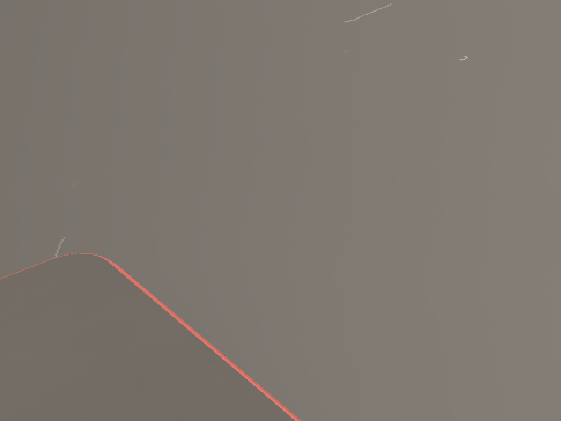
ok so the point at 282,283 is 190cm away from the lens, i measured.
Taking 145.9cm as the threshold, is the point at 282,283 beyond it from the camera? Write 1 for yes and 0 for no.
1
